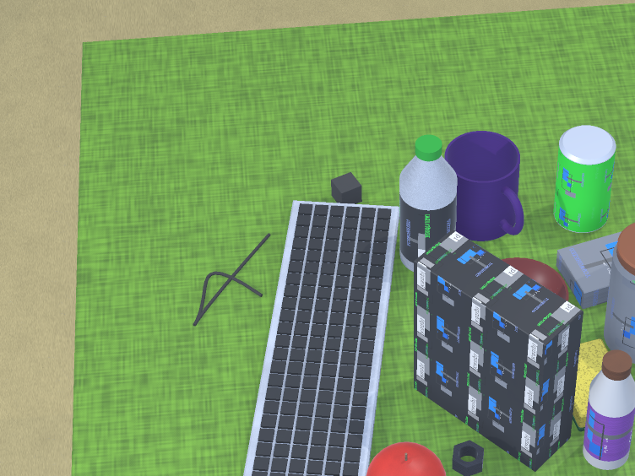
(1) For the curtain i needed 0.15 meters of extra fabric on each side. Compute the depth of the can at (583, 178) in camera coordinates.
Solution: roughly 2.08 meters
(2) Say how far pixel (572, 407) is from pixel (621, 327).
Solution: roughly 0.13 meters
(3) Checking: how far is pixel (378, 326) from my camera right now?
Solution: roughly 2.05 meters
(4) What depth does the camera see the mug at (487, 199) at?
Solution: roughly 2.1 meters
